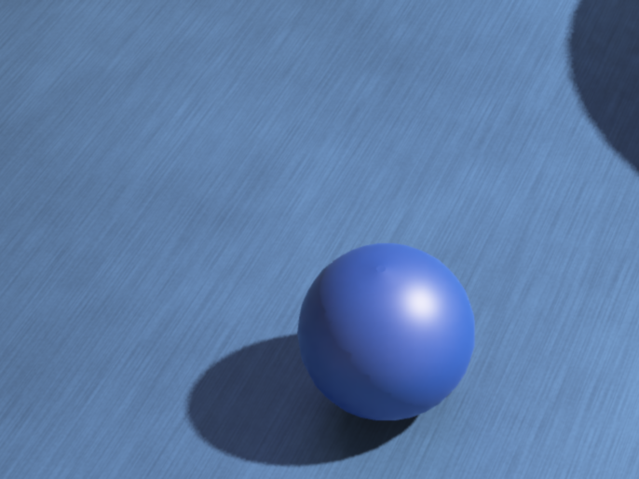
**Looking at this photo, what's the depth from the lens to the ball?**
About 311 mm

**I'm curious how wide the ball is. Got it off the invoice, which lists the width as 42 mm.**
42 mm

